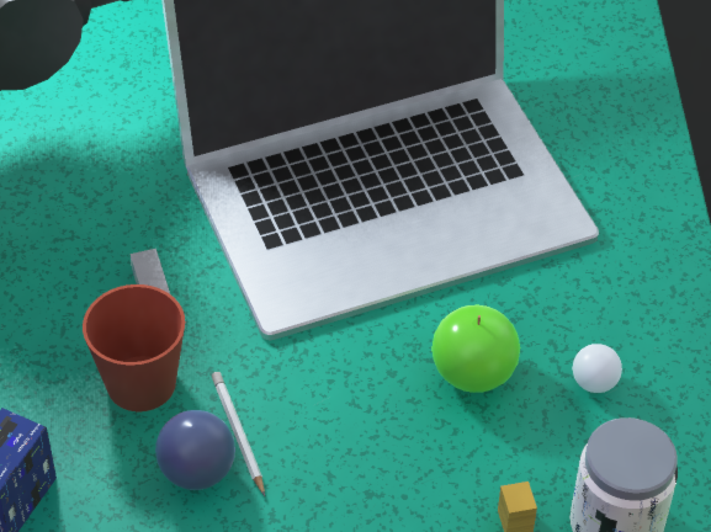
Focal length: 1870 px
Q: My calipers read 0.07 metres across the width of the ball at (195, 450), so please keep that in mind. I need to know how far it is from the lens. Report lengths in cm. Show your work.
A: Real size = 7.0 cm (as stated)
Edge pixels: (155, 450), (234, 450)
Size in pixels = 234 − 155 = 79 px
Distance from the camera = focal length × real size ÷ size in pixels = 1870 × 7.0 ÷ 79 = 165.7 cm
